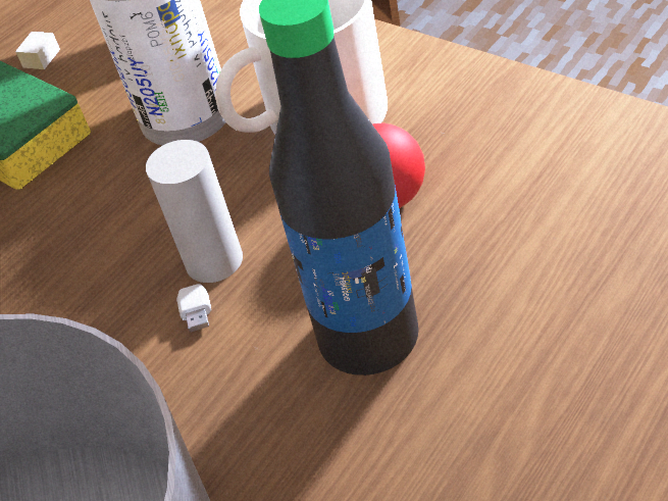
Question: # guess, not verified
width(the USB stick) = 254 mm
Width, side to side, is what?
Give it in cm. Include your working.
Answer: Depth: about 62.3 cm
Opposite edges: (180, 312), (209, 303)
Size in pixels = sqrt((209 - 180)^2 + (312 - 303)^2) = 30 px
Focal length: about 1030 px
Physical size = depth * size in pixels / focal length = 62.3 * 30 / 1030 = 1.8 cm
